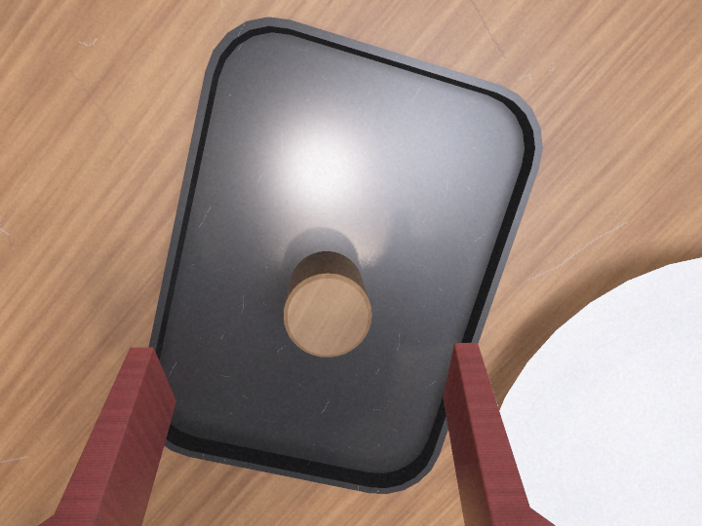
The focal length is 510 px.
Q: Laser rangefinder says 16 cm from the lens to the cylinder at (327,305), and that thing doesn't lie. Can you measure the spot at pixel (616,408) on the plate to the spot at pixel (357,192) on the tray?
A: 14.4 cm
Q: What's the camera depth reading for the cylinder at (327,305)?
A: 16 cm
